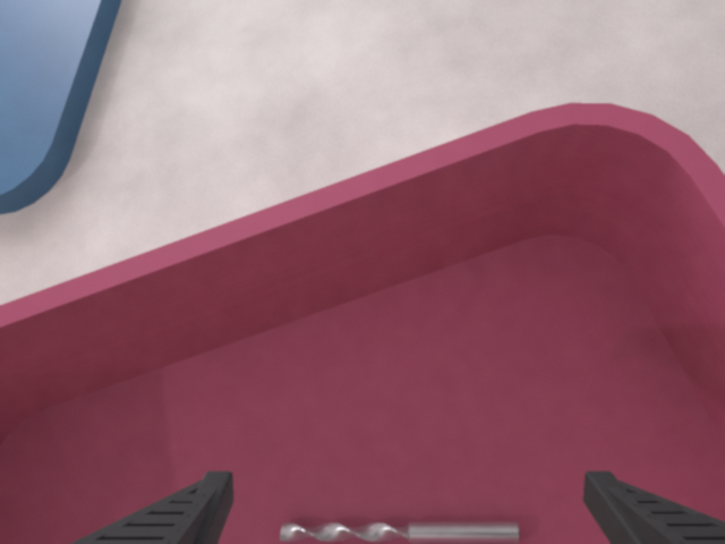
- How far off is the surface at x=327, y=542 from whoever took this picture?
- 205 mm
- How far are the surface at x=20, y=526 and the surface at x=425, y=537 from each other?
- 158 mm
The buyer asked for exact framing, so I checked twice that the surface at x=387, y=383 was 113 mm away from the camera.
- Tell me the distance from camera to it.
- 113 mm
